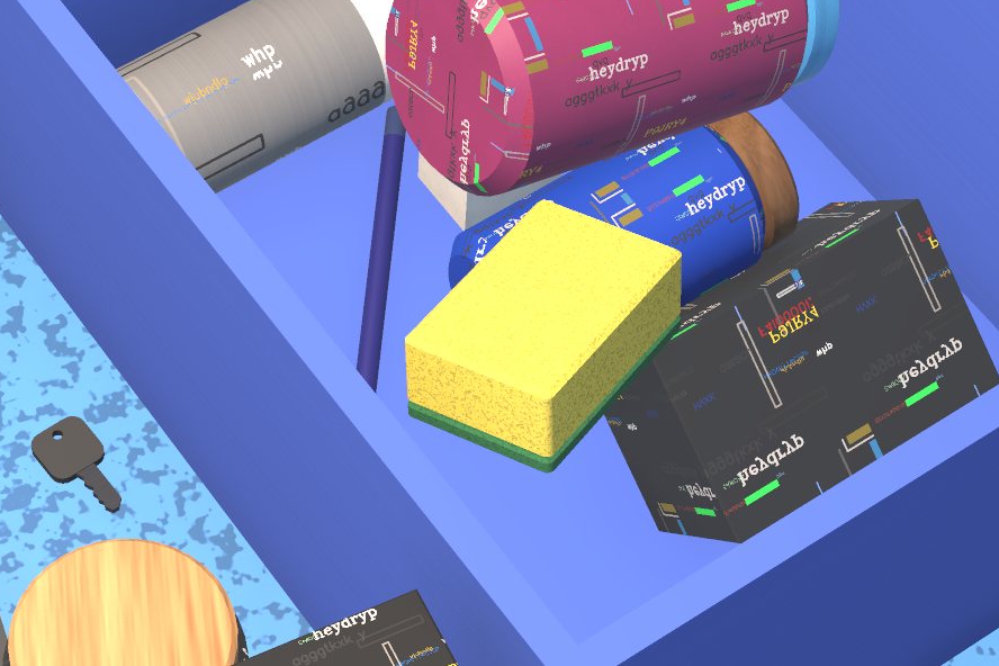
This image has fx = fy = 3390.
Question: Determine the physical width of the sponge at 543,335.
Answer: 6.4 cm

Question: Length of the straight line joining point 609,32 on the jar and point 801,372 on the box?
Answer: 15.2 cm

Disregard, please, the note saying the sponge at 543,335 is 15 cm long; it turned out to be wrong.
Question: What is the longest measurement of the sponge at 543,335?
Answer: 9.2 cm

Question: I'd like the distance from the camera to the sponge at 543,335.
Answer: 109.3 cm

